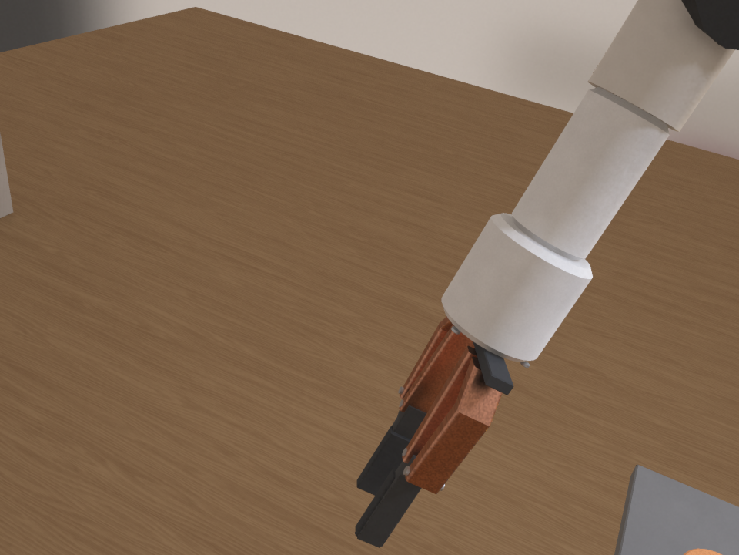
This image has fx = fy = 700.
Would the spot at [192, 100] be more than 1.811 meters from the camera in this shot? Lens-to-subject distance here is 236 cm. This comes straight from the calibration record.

Yes.

